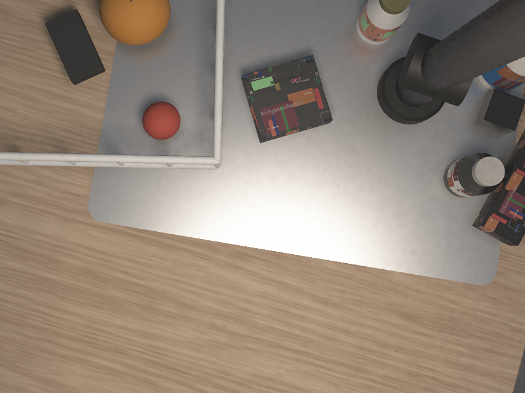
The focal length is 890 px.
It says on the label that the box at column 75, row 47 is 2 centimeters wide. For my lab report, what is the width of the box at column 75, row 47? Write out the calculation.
Real size = 2.0 cm (as stated)
There's nothing to calculate: the width is 2.0 cm.
